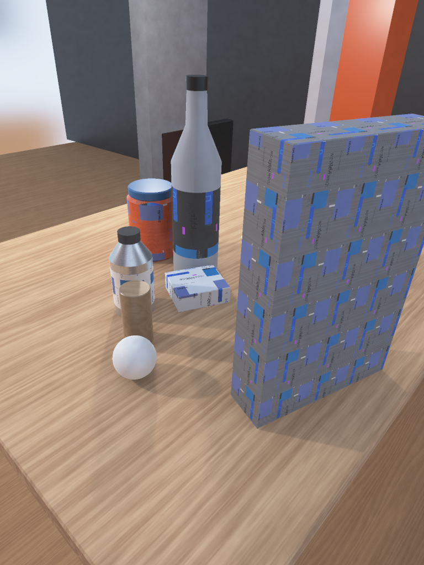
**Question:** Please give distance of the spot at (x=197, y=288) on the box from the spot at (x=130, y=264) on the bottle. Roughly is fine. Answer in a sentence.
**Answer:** A straight line from the spot at (x=197, y=288) on the box to the spot at (x=130, y=264) on the bottle would be 11 cm long.

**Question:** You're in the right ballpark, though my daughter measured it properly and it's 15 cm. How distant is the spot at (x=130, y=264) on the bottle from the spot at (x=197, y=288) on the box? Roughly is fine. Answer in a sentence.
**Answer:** The spot at (x=197, y=288) on the box and the spot at (x=130, y=264) on the bottle are 15 cm apart.

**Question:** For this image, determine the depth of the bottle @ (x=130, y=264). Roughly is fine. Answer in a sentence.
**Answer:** The camera sees the bottle @ (x=130, y=264) at a depth of 71 cm.

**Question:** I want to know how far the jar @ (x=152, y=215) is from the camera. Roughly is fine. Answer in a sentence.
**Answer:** The distance from the camera to the jar @ (x=152, y=215) is 89 cm.

